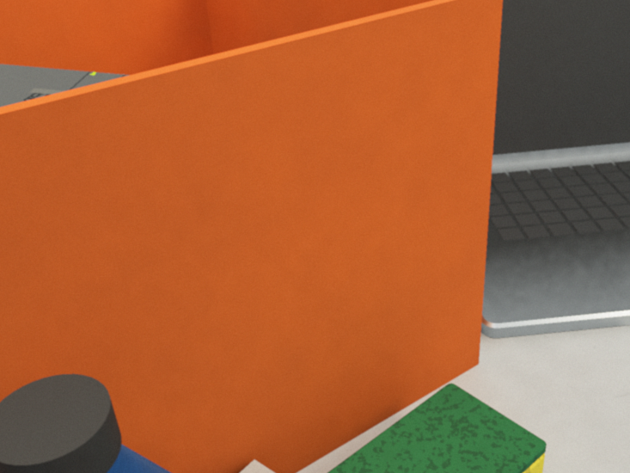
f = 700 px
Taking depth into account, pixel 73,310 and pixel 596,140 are 52.3 centimetres apart.
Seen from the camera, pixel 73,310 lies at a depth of 25.3 centimetres.
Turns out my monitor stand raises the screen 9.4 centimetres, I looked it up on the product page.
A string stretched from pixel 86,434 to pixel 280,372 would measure 17 centimetres.
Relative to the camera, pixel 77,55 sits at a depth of 50.7 centimetres.
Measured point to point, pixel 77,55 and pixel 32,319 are 31.5 centimetres apart.
